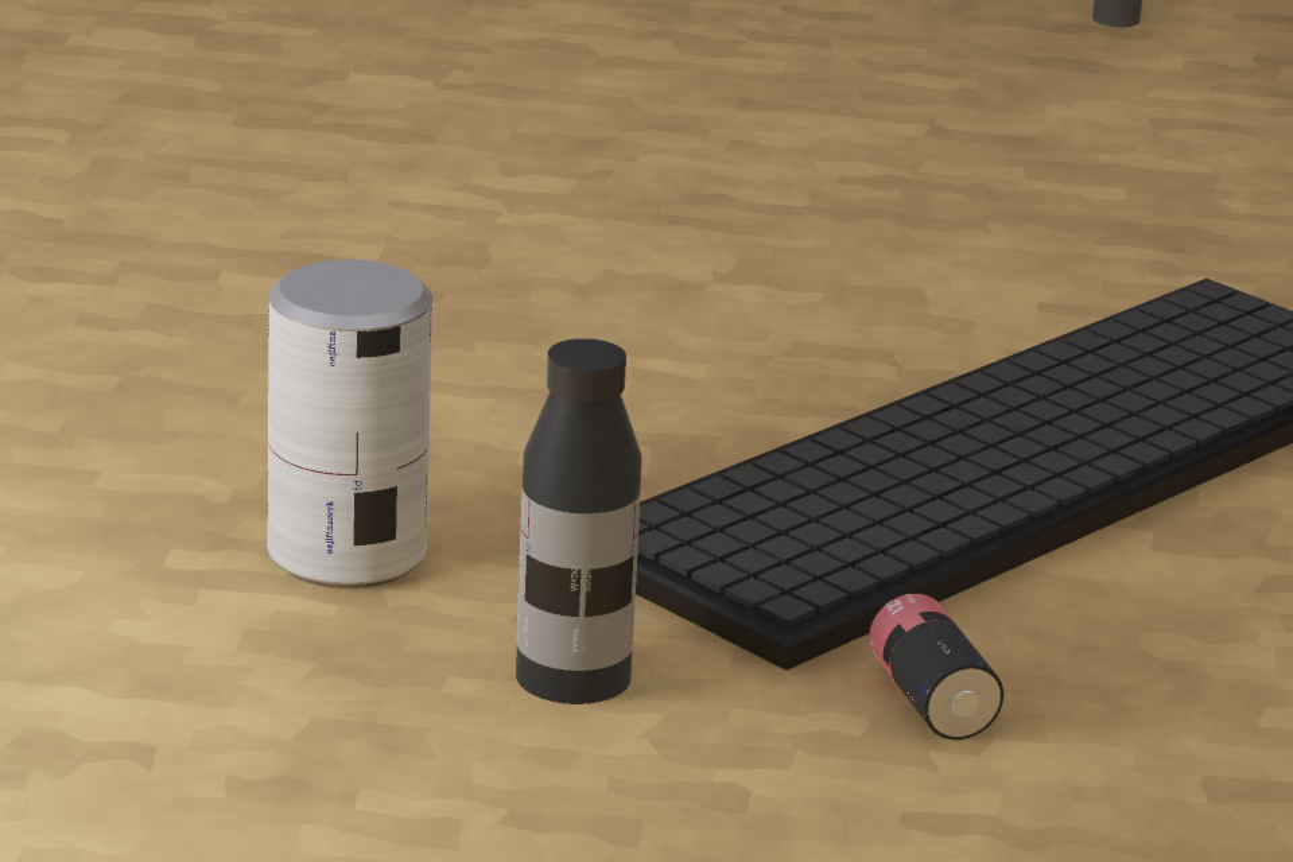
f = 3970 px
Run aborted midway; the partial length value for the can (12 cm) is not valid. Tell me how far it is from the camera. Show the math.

Real span ≈ 13.4 cm
Edges: (350, 260), (350, 587)
Apparent span = 587 - 260 = 327 px
Distance from the camera = focal length · real span / apparent span = 3970 · 13.4 / 327 = 162.7 cm
